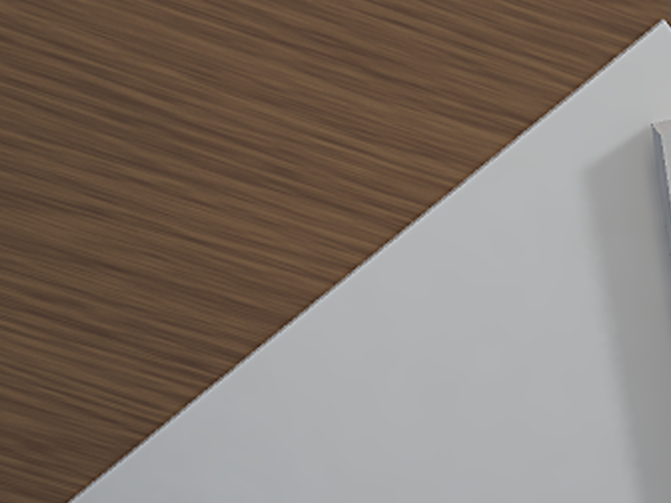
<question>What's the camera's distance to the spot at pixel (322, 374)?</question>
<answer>About 0.245 metres</answer>
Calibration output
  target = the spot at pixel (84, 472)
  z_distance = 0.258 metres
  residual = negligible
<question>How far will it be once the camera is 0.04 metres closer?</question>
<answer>0.218 metres</answer>
